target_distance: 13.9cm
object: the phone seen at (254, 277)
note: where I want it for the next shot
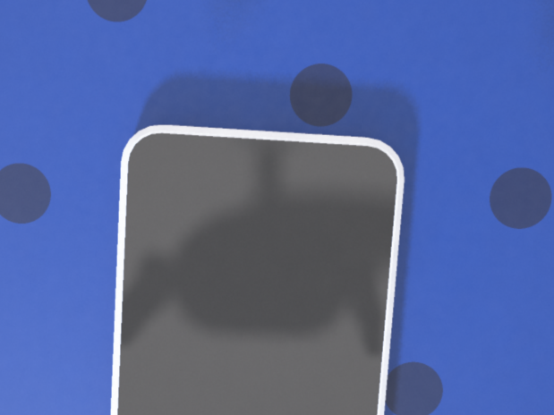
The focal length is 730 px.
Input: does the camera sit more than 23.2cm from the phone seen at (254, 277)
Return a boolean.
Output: False
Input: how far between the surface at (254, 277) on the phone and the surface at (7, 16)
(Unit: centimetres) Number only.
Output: 9.4
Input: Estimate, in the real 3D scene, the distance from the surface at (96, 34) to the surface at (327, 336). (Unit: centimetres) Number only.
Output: 9.9
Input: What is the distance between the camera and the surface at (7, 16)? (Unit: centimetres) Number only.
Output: 18.7
